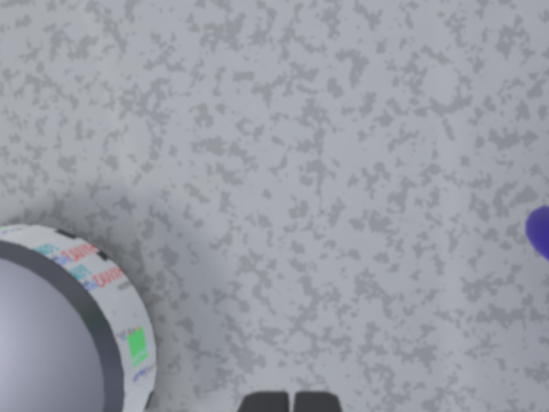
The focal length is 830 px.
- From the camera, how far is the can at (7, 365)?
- Measured from the camera, the can at (7, 365) is 25.2 centimeters away.
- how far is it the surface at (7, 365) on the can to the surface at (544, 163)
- The distance from the surface at (7, 365) on the can to the surface at (544, 163) is 16.9 centimeters.
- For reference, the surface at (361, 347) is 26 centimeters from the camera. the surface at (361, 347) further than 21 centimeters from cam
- Yes
